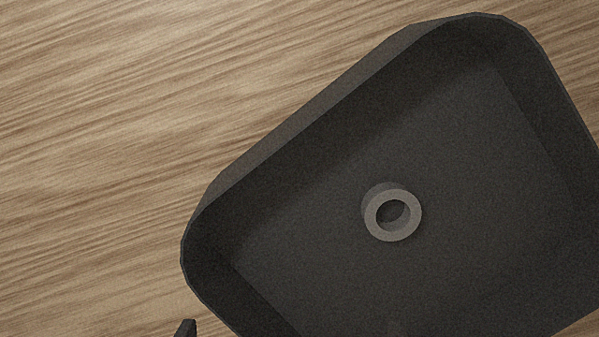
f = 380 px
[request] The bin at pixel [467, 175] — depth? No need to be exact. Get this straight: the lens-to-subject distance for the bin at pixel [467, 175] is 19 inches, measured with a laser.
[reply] 19 inches
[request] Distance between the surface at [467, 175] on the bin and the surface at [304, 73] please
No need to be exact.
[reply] 10 inches
